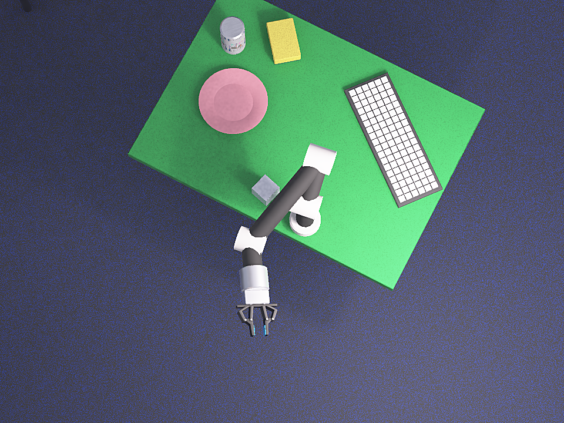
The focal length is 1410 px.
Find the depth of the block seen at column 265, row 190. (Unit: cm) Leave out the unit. 372
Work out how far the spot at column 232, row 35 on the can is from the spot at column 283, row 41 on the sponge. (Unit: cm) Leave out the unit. 16
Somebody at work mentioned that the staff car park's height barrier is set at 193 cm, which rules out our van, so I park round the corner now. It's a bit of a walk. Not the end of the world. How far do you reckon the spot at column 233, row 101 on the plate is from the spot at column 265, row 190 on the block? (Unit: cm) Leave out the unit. 28
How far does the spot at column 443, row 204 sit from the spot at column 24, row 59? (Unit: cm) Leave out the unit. 145
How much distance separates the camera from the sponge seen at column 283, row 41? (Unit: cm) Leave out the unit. 384
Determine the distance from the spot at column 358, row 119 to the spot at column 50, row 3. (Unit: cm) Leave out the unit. 138
